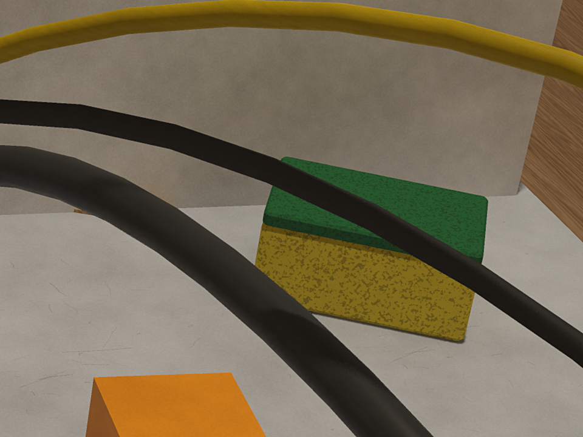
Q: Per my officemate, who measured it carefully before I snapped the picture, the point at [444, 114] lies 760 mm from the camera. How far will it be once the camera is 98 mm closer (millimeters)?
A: Going by the figure you gave, it's 662 mm.
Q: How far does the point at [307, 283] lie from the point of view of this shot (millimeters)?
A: 675 mm from the camera.
